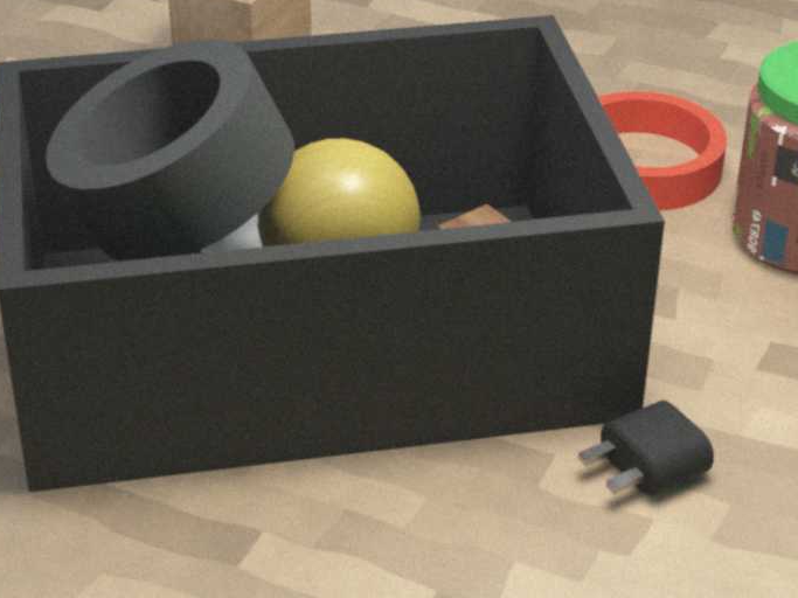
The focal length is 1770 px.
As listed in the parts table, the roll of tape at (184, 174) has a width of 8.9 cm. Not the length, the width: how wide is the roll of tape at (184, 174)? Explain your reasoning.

Actual size: about 8.9 cm (as stated)
No estimate is needed, so the answer is 8.9 cm.
